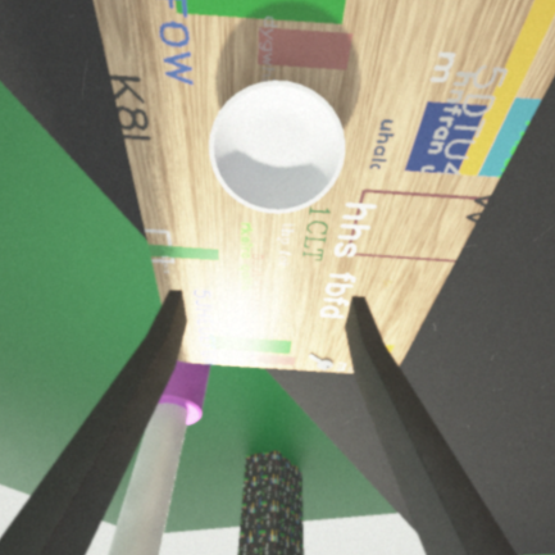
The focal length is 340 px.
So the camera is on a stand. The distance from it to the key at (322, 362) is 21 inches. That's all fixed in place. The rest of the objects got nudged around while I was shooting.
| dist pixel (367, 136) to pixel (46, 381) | 122.6 inches |
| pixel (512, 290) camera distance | 16.8 inches |
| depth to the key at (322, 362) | 21 inches |
